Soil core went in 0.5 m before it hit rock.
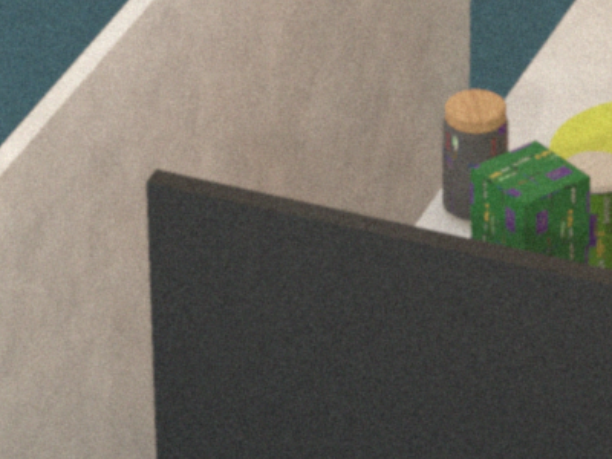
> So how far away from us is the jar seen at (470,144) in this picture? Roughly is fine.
Maybe 4.1 m.
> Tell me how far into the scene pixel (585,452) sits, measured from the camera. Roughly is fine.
Approximately 3.4 m.
